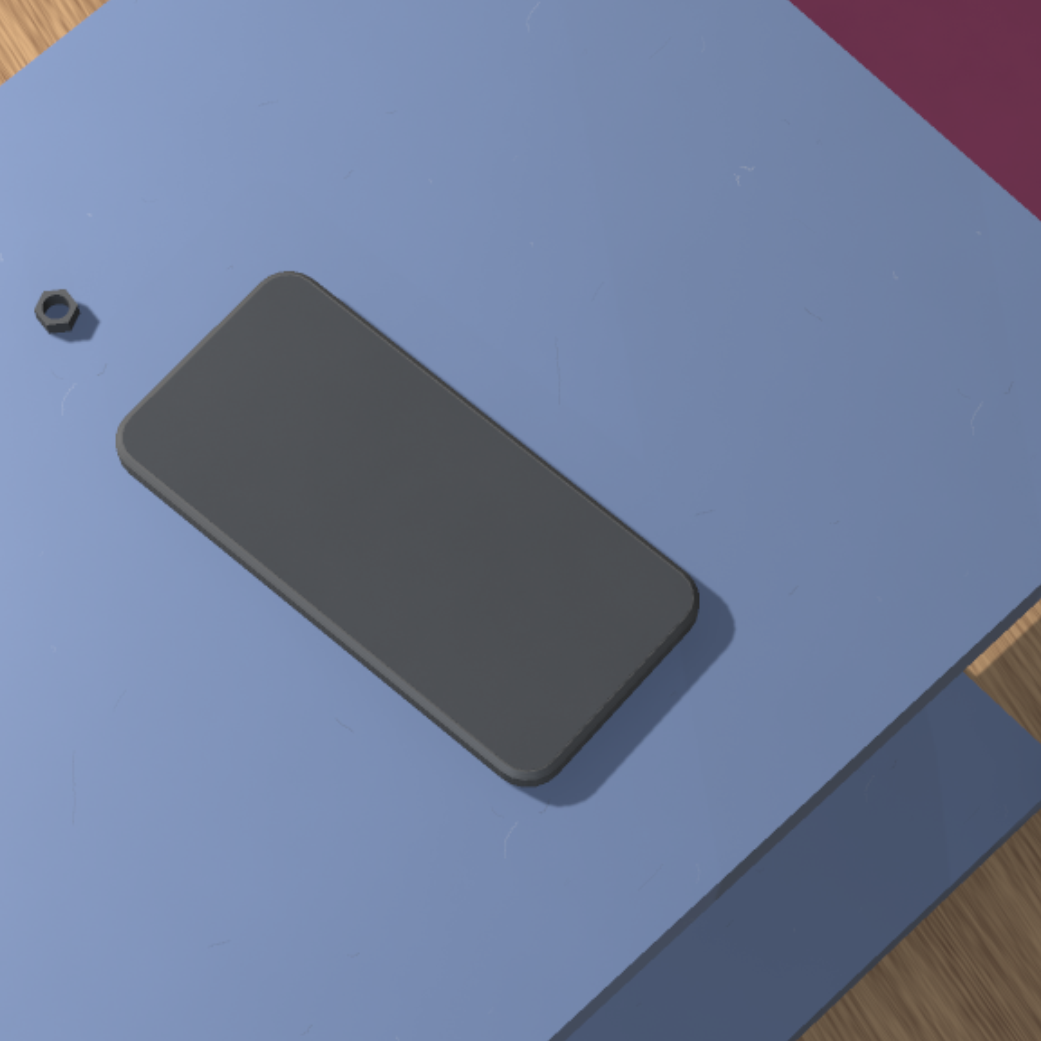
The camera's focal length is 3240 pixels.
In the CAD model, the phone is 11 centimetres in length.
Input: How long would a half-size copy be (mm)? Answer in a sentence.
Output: That comes to 55 millimeters.
